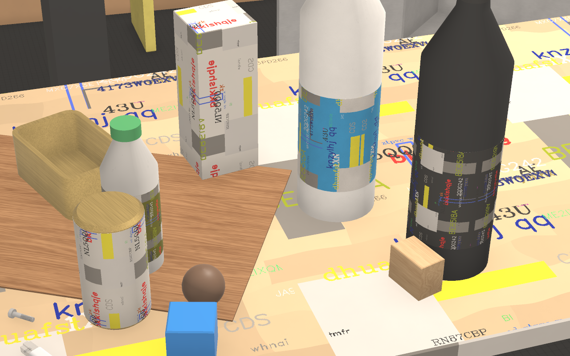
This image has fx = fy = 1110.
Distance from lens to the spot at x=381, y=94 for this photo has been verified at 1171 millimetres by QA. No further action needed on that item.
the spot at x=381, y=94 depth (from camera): 1171 millimetres
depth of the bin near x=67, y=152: 1060 millimetres
